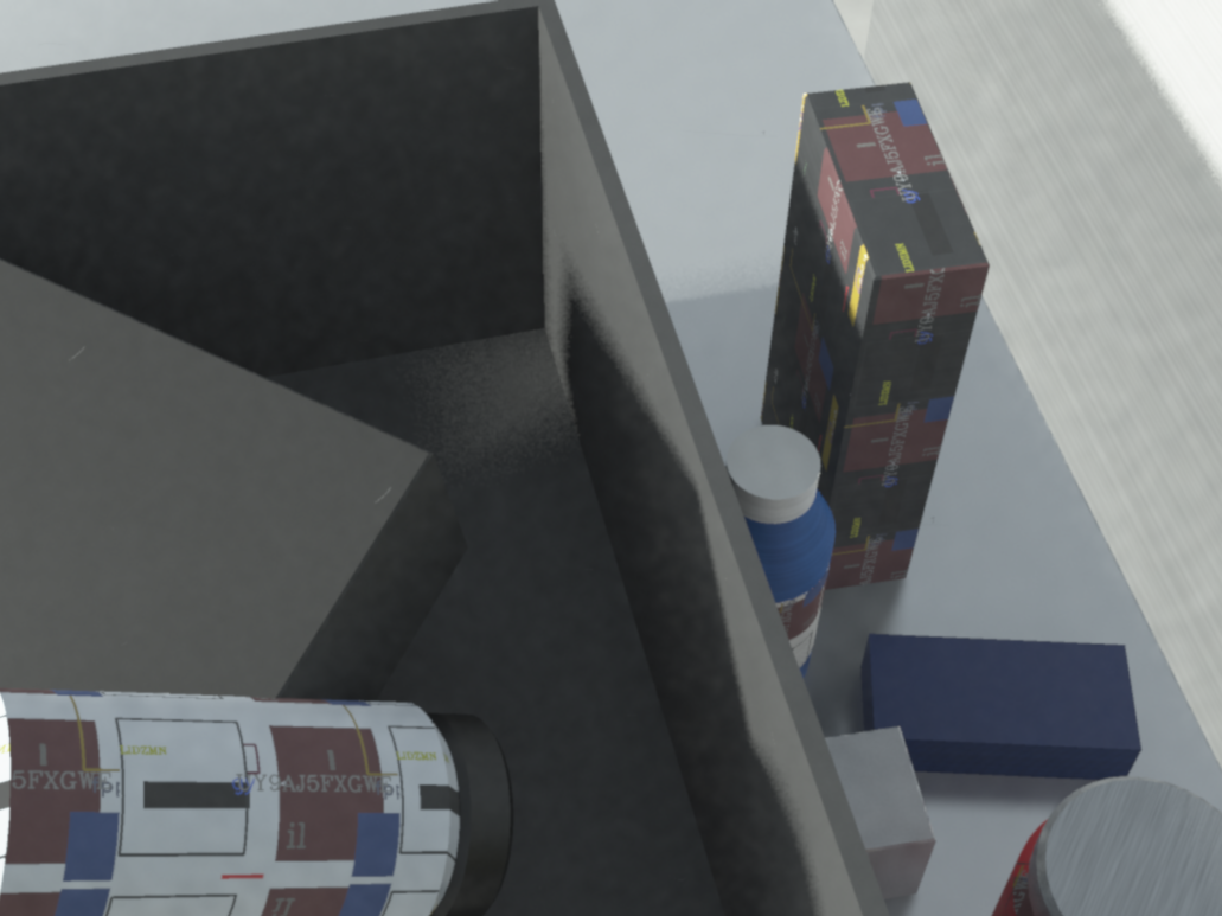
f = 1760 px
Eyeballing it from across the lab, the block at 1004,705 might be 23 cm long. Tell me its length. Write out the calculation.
Distance from the camera ≈ 61.4 cm
Endpoints: (863, 701), (1136, 713)
Span in pixels = √((1136 − 863)² + (713 − 701)²) = 273 px
Actual span = distance from the camera × span in pixels ÷ focal length = 61.4 × 273 ÷ 1760 = 9.5 cm
